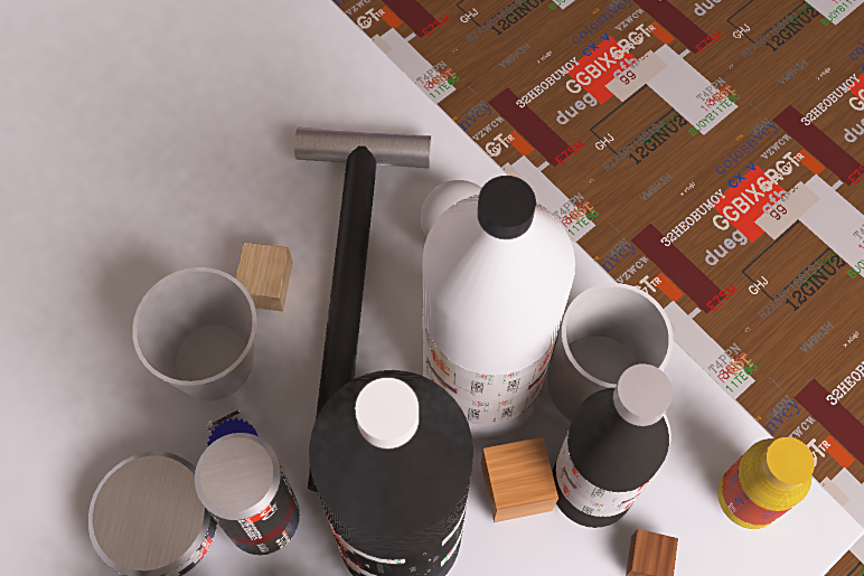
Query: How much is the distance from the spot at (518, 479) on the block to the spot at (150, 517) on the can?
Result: about 0.254 m
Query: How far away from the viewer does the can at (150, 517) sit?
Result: about 0.805 m
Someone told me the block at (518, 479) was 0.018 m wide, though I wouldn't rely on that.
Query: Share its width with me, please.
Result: about 0.045 m
